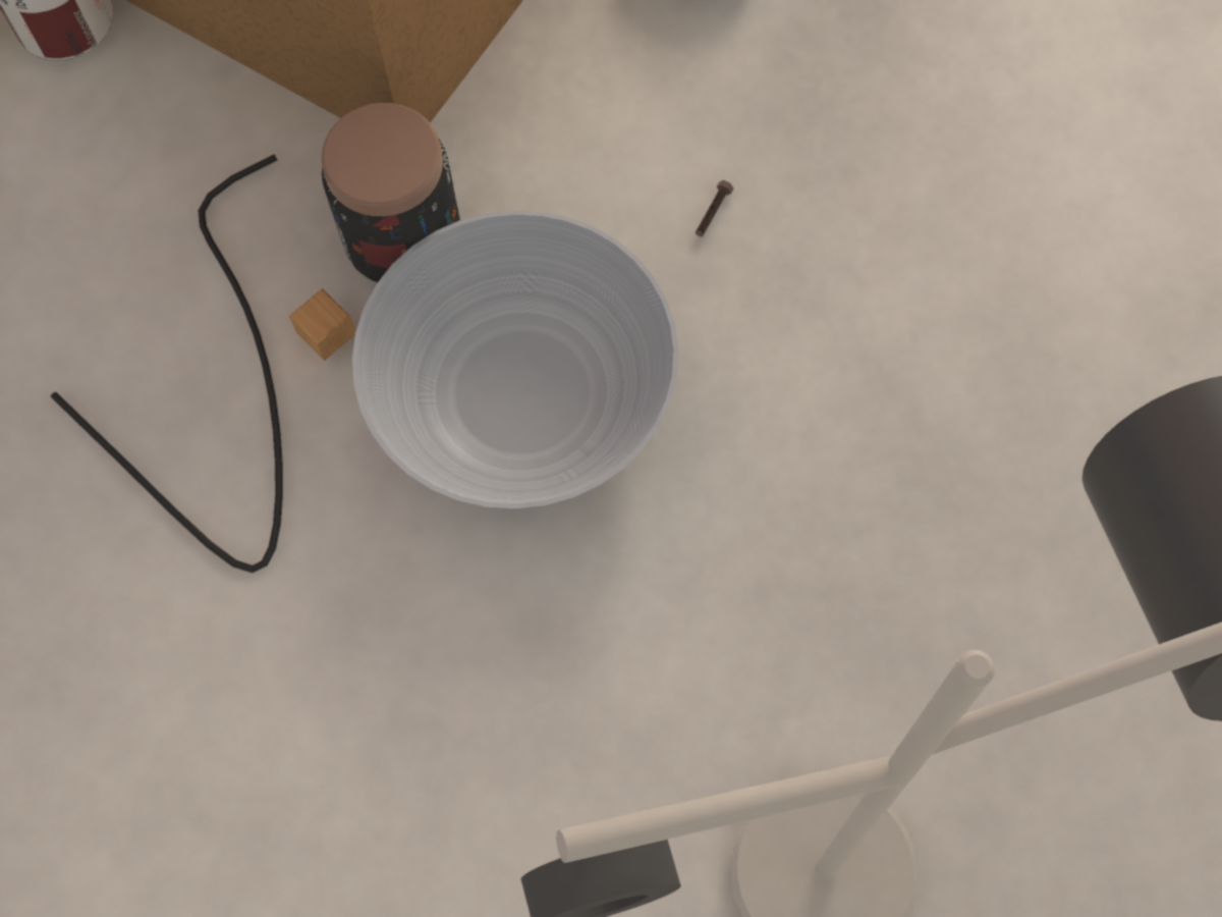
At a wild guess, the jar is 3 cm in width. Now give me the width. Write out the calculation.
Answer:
Distance ≈ 99.8 cm
Opposite edges: (330, 208), (449, 167)
Span in the image = √((449 - 330)² + (208 - 167)²) = 126 px
Focal length ≈ 1710 px
True span = distance · span in the image / focal length = 99.8 · 126 / 1710 = 7.4 cm
